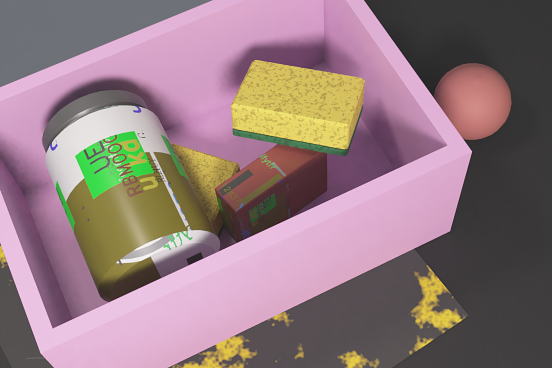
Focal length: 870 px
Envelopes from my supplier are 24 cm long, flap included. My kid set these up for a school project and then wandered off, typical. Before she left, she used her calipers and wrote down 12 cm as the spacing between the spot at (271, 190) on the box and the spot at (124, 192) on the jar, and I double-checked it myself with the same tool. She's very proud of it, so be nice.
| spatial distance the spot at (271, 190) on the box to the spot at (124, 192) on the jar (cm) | 12 |
